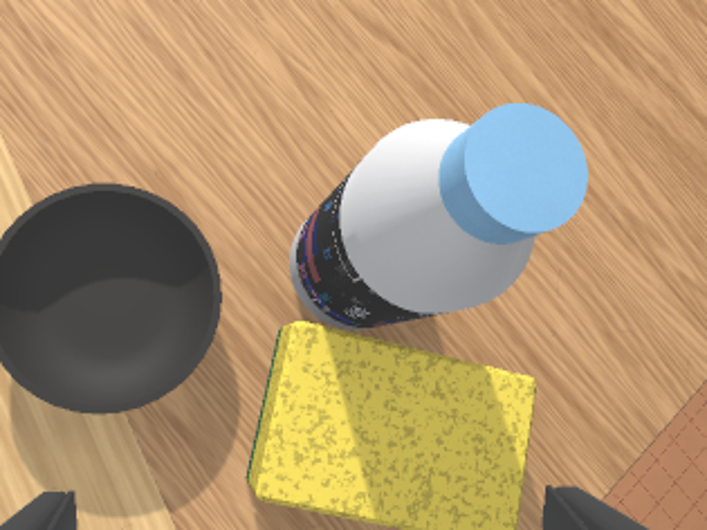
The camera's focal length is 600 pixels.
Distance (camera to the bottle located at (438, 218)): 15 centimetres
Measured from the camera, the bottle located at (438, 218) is 15 centimetres away.
